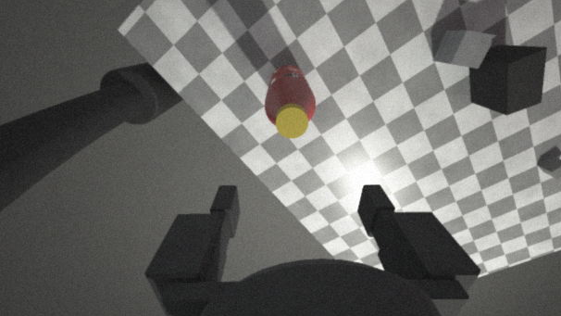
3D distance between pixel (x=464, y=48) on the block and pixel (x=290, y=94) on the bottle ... 26.4 cm.
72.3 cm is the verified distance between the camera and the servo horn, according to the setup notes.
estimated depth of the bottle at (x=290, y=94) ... 22.1 cm.
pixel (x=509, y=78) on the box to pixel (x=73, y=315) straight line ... 302 cm.
